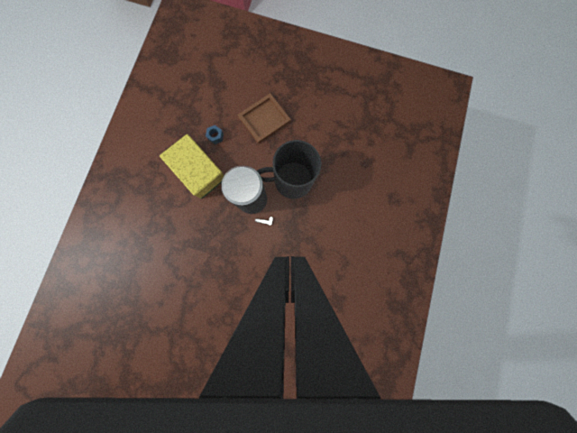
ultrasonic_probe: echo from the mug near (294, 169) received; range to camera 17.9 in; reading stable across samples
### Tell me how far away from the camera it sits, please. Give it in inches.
The answer is 17.9 in.

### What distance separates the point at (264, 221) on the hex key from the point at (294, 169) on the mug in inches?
I get 5.3 in.

